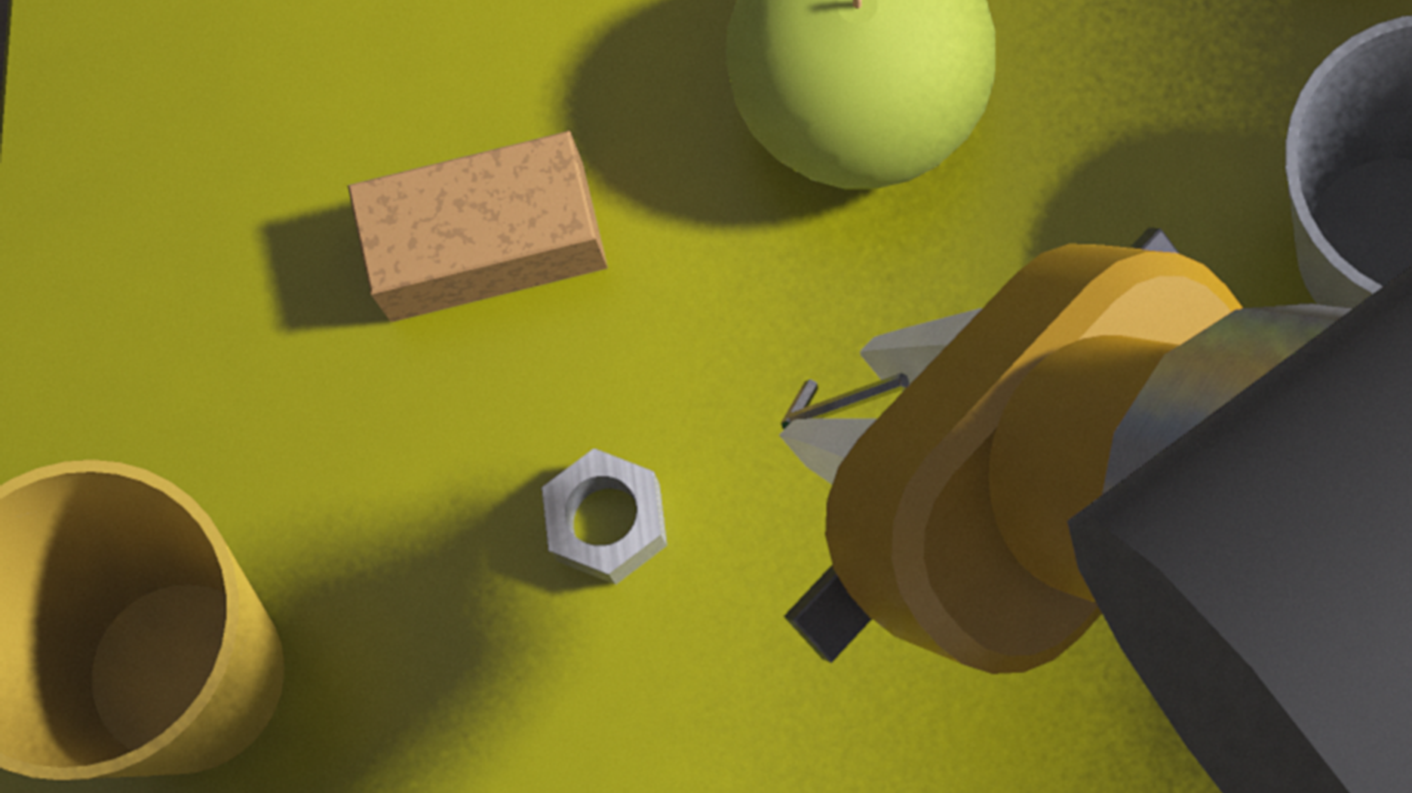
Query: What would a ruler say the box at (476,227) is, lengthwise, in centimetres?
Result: 6.7 centimetres
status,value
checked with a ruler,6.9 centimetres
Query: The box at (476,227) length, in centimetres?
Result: 6.9 centimetres
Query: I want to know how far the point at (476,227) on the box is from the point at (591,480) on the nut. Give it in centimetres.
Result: 8.3 centimetres
